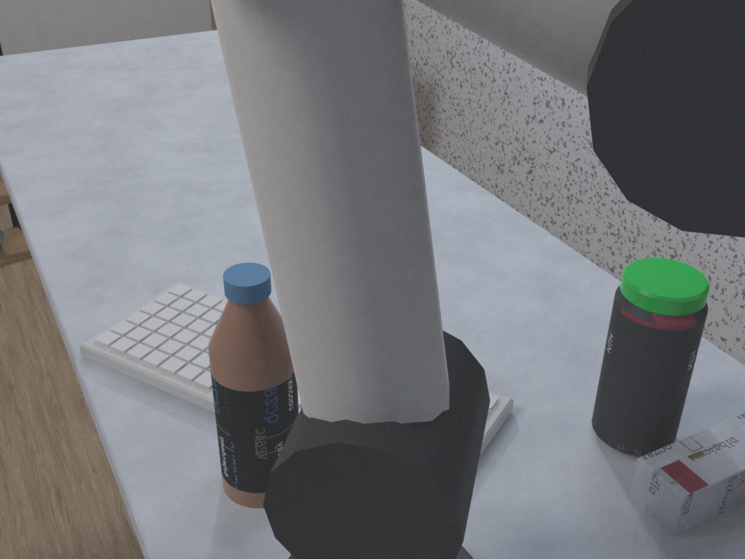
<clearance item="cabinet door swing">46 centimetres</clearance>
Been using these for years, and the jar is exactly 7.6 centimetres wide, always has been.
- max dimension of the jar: 18.4 centimetres
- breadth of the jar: 7.6 centimetres
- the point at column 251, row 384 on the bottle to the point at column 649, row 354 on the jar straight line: 34.1 centimetres
